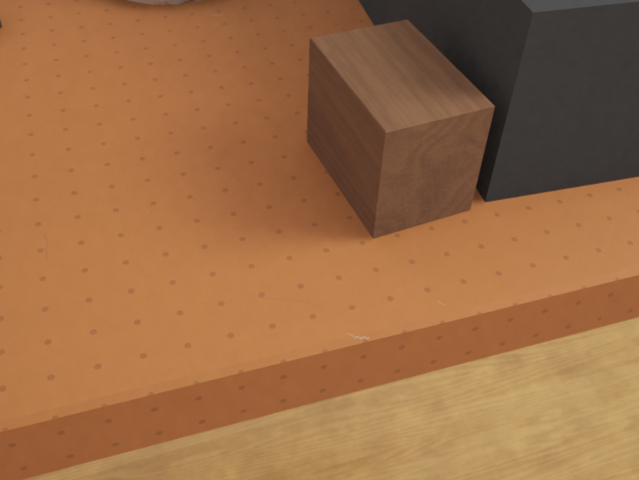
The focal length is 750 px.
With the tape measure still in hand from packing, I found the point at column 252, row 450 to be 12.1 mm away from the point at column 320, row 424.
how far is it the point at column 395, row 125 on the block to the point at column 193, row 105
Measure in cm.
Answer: about 11.2 centimeters
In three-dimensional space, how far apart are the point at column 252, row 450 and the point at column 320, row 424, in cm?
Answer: Roughly 12.1 centimeters. The 12.1 mm figure must have the wrong number or unit.
